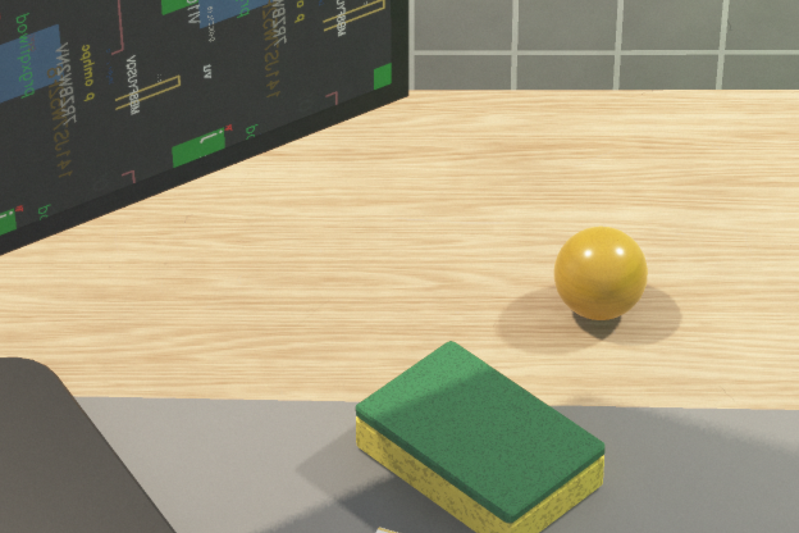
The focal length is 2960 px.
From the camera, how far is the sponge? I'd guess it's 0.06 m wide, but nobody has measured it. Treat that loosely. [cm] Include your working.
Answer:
Physical size ≈ 6.5 cm
Edge pixels: (436, 504), (520, 387)
Apparent size = sqrt((520 - 436)^2 + (504 - 387)^2) = 144 px
Distance from the camera = focal length * physical size / apparent size = 2960 * 6.5 / 144 = 133.6 cm
